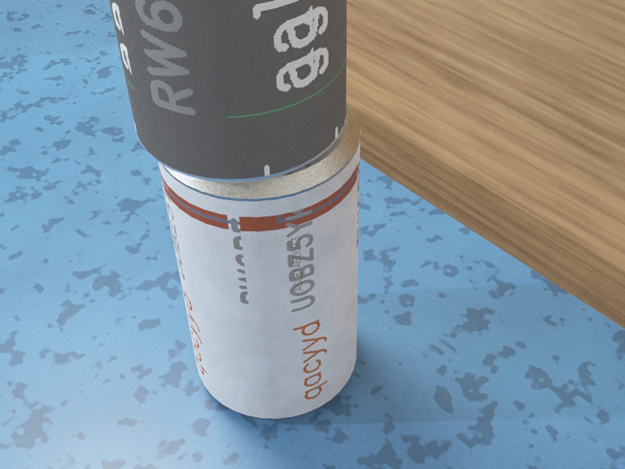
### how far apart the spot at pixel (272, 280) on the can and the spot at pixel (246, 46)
0.088 m

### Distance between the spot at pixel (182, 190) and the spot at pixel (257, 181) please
0.026 m

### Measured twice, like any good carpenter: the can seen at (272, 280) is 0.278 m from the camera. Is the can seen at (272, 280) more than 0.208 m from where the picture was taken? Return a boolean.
true

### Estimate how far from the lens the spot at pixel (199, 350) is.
0.326 m

